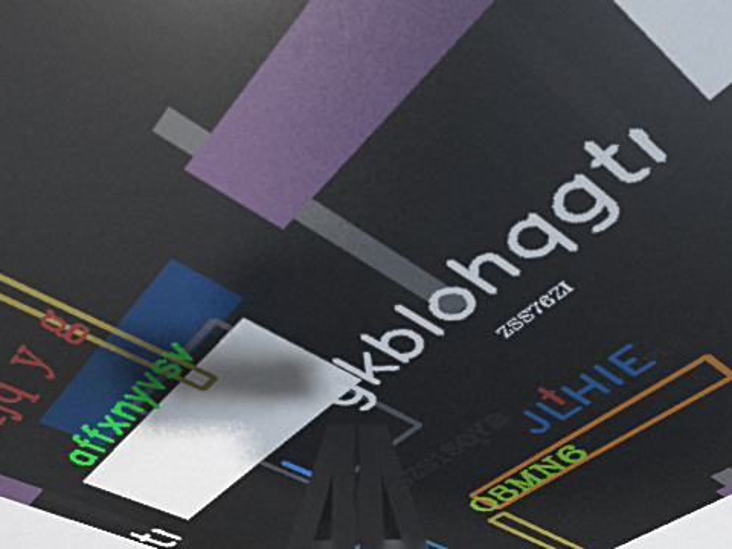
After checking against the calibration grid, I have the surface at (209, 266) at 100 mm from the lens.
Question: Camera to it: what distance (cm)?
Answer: 10

